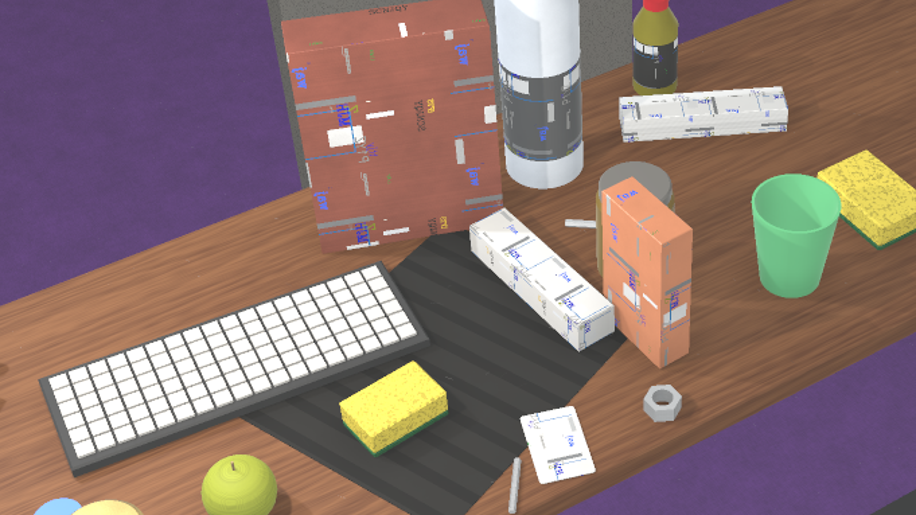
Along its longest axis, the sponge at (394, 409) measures 0.09 m.
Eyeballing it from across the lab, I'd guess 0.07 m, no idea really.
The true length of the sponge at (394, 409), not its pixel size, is 0.09 m.
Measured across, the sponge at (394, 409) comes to 0.06 m.
